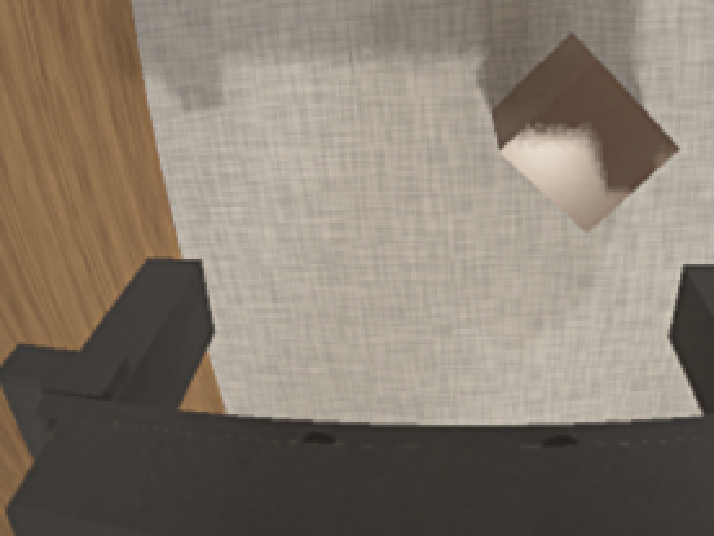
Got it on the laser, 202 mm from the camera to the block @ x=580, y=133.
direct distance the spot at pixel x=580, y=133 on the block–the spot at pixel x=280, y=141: 118 mm
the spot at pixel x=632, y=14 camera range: 219 mm
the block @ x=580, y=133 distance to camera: 202 mm
